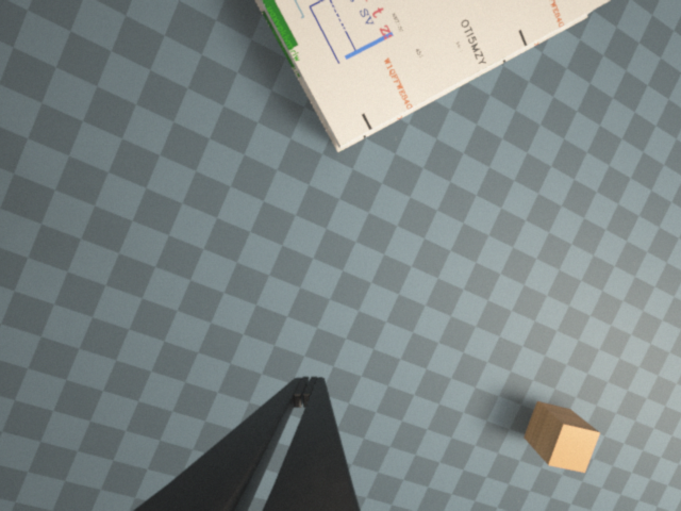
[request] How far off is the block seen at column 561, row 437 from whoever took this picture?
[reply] 9.5 inches.
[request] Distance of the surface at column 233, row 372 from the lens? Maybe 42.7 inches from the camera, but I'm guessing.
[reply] 10 inches.
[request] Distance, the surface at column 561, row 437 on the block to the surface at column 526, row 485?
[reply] 2.8 inches.
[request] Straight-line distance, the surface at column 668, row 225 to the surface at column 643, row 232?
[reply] 0.9 inches.
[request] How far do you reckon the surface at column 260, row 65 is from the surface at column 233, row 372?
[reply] 7.6 inches.
